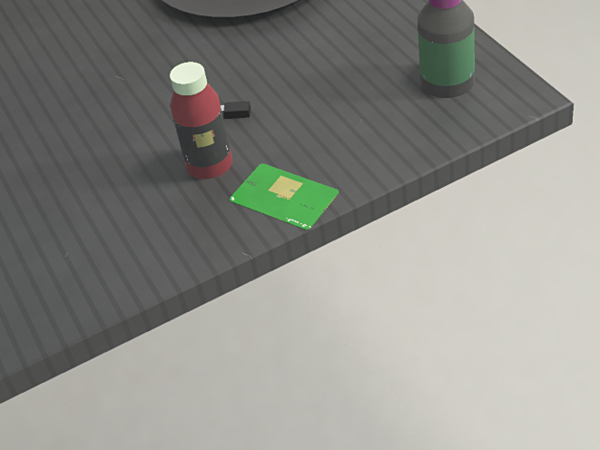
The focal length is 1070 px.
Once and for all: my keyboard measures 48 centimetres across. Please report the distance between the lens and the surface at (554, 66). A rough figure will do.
247 centimetres.
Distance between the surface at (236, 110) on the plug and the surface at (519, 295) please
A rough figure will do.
112 centimetres.
